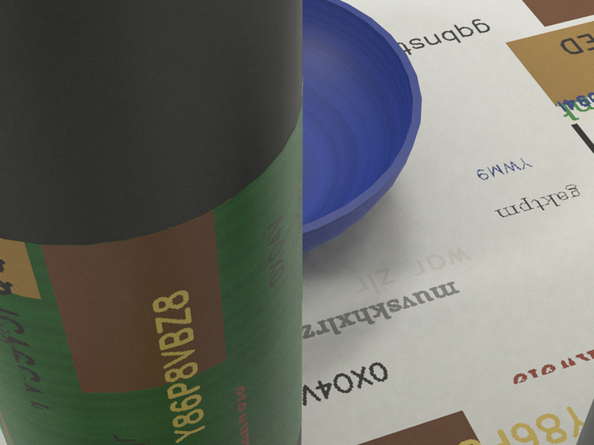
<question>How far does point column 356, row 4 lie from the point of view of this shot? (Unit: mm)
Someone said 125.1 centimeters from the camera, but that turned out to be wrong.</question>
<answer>458 mm</answer>
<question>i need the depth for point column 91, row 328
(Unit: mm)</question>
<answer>186 mm</answer>
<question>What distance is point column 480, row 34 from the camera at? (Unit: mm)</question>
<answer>444 mm</answer>
